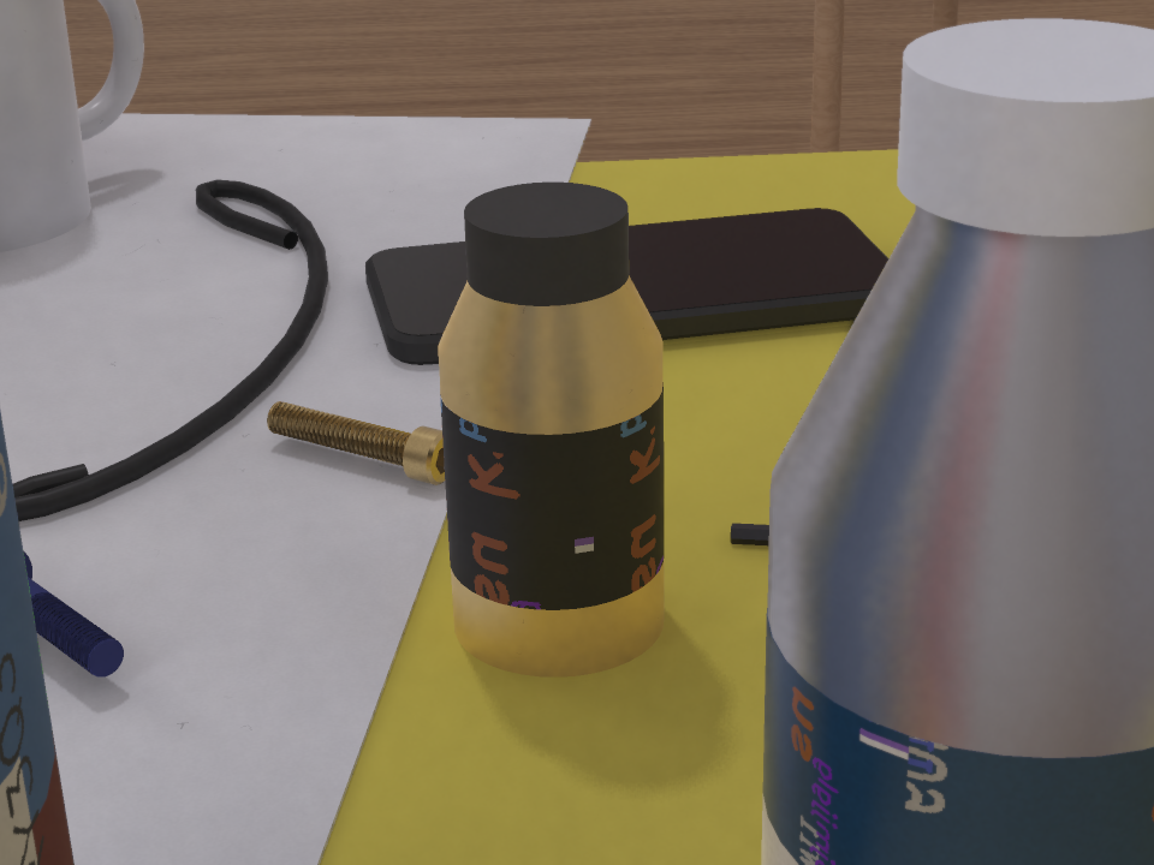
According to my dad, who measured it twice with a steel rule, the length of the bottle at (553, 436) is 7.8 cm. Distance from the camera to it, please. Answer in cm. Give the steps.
Real size = 7.8 cm (given)
Edges: (542, 183), (565, 675)
Size in pixels = √((565 − 542)² + (675 − 183)²) = 493 px
Focal length ≈ 2030 px
Distance = focal length × real size ÷ size in pixels = 2030 × 7.8 ÷ 493 = 32.1 cm
